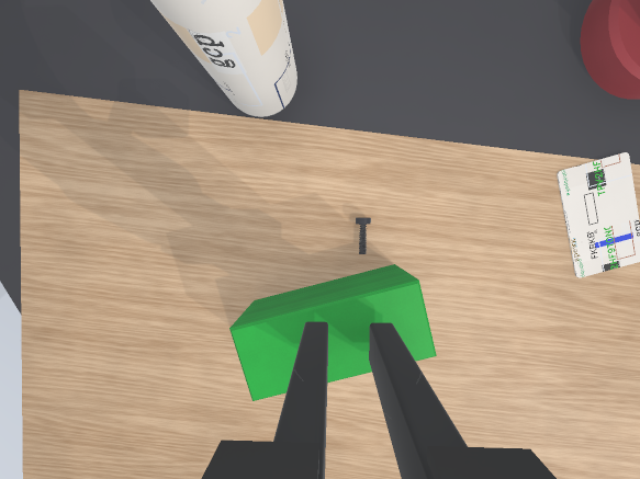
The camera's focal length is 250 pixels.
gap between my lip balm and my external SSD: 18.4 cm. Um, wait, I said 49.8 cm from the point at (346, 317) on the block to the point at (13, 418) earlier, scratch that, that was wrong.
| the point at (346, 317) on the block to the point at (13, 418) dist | 55.9 cm |
